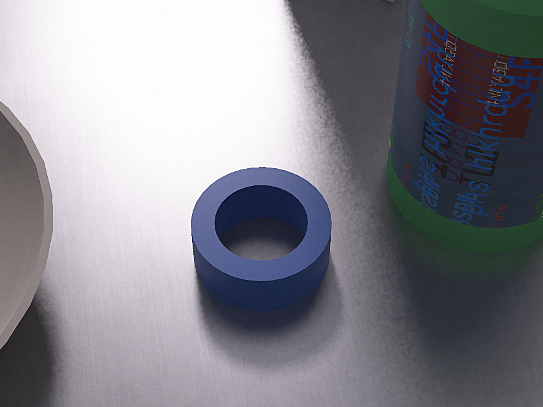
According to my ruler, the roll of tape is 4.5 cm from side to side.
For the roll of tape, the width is 4.5 cm.
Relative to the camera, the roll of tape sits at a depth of 40.8 cm.
